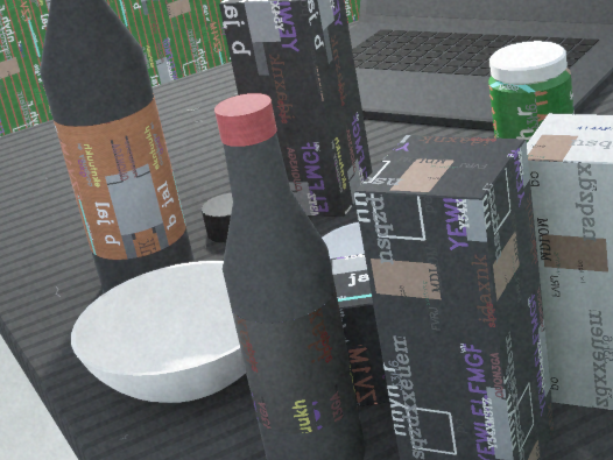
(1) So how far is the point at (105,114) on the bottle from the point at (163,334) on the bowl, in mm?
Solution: 163 mm
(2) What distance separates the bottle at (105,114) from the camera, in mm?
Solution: 895 mm
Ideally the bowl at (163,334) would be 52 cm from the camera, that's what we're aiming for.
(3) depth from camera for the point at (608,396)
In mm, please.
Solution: 738 mm
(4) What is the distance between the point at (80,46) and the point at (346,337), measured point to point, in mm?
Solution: 290 mm
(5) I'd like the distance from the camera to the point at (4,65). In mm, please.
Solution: 3560 mm
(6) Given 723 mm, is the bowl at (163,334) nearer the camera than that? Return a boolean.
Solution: False
